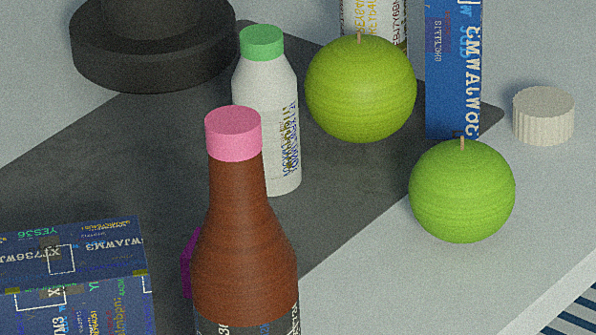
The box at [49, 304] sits 46.5 inches from the camera.
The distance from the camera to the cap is 56.2 inches.
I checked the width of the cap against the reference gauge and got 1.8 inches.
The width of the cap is 1.8 inches.
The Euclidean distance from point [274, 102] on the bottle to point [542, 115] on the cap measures 8.4 inches.
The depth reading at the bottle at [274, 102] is 53.7 inches.
